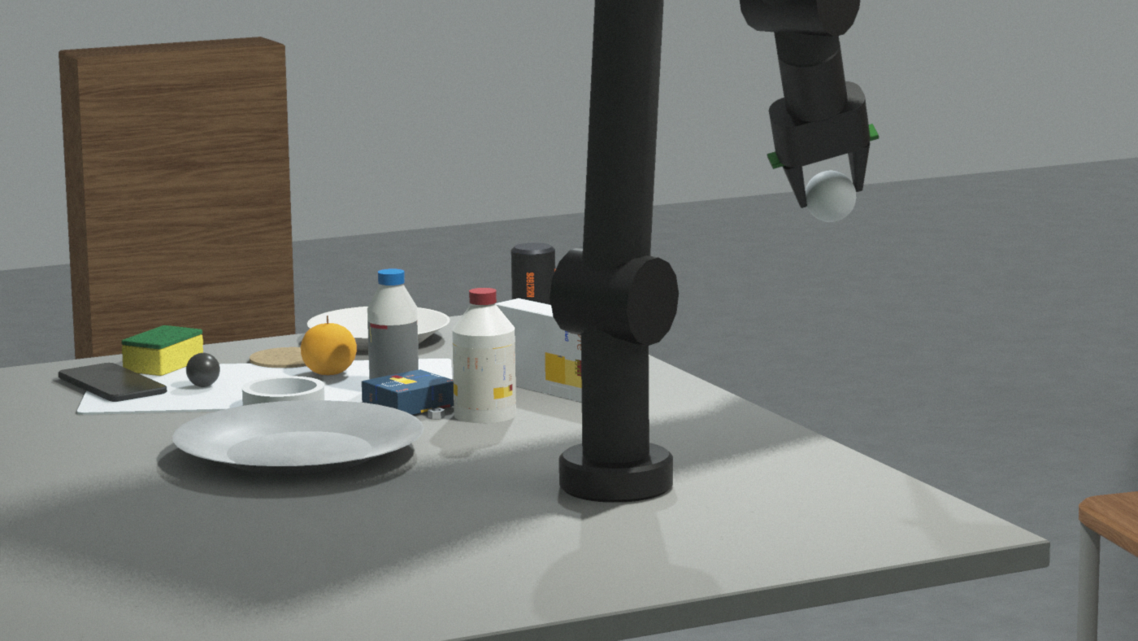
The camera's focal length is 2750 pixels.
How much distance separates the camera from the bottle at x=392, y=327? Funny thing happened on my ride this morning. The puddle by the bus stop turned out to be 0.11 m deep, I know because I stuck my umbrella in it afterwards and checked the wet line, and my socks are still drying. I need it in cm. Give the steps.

Physical size ~ 11.9 cm
Edges: (391, 269), (393, 373)
Size in the image = sqrt((393 - 391)**2 + (373 - 269)**2) = 104 px
Depth = focal length * physical size / size in the image = 2750 * 11.9 / 104 = 314.7 cm
